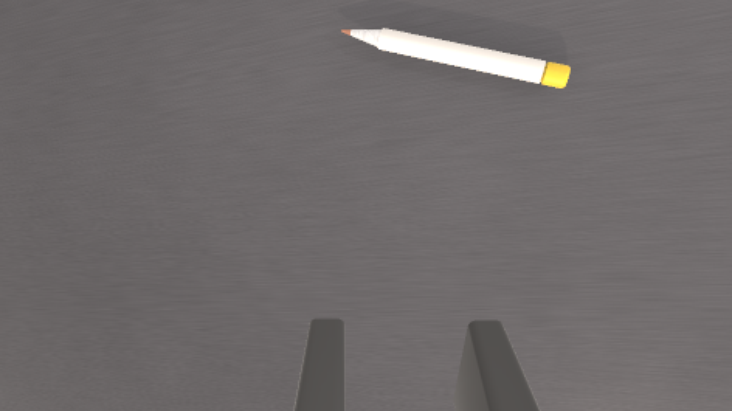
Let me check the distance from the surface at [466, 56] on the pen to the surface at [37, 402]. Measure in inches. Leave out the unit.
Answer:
15
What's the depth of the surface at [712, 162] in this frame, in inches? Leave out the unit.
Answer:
9
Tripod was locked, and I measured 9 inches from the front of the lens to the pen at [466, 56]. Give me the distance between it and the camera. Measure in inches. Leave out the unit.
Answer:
9
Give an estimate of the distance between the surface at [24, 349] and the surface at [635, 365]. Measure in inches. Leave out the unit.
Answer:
16
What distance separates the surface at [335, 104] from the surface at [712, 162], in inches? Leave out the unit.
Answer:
6
